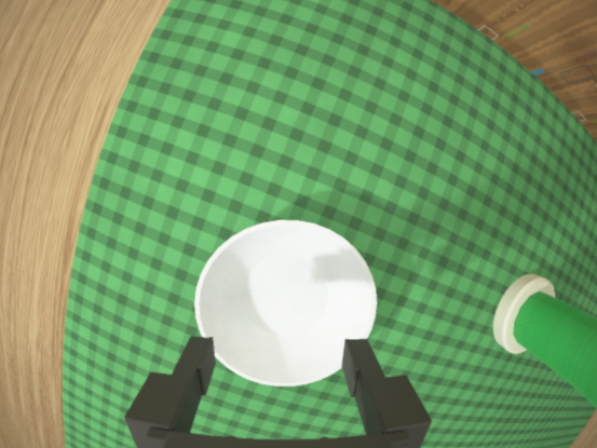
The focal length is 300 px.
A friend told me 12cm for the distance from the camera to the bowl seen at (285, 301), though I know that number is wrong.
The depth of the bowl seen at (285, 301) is 24.3cm.
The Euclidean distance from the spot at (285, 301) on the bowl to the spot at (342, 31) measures 23.4cm.
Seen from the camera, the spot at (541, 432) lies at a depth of 32cm.
